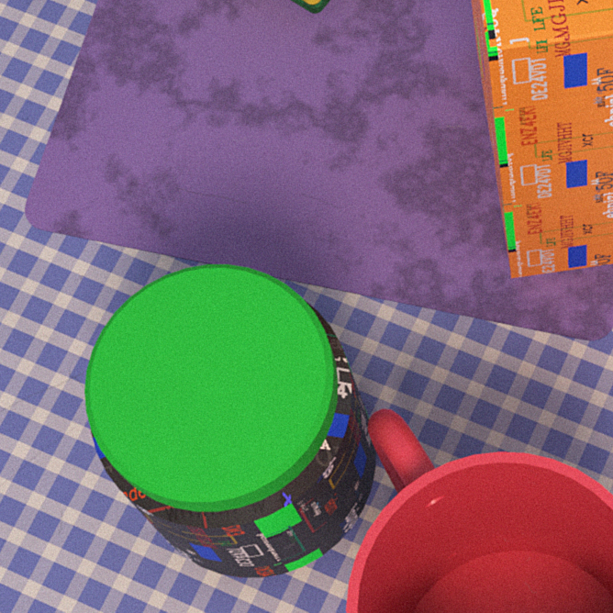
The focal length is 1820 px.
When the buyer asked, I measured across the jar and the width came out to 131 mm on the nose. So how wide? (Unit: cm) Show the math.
Real span = 13.1 cm (from the question)
No estimate is needed, so the answer is 13.1 cm.
